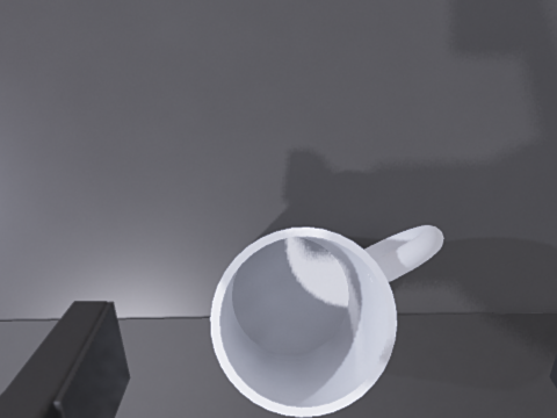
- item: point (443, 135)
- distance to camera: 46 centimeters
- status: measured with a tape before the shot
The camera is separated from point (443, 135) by 46 centimeters.
